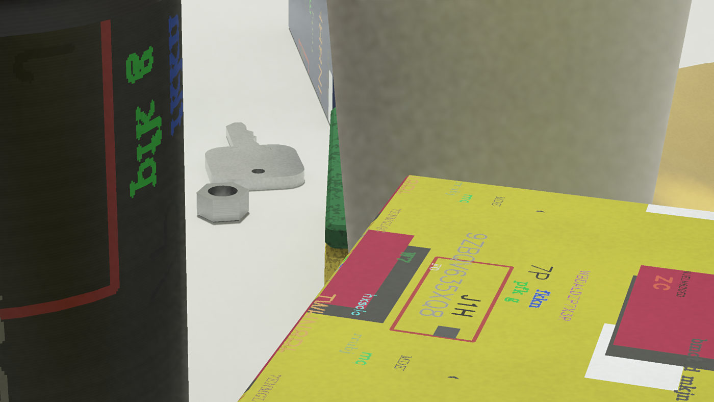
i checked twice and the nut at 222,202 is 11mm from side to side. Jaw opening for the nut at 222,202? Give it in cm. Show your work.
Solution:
Physical size: about 1.1 cm (your figure)
Answer: 1.1 cm
